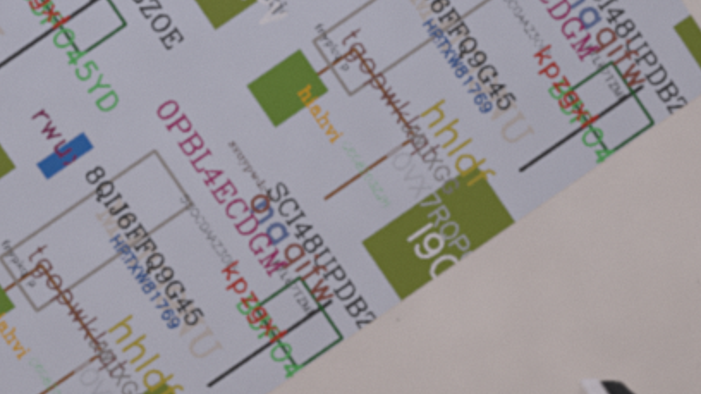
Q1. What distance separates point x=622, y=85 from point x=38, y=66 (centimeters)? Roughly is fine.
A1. ~21 cm

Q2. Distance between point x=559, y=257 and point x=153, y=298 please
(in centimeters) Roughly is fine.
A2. ~14 cm

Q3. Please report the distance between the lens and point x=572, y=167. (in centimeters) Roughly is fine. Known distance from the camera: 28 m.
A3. Roughly 28 cm. The 28 m figure must have the wrong number or unit.

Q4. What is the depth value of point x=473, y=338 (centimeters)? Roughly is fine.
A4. ~28 cm

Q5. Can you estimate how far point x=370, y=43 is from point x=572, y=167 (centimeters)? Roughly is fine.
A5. ~8 cm

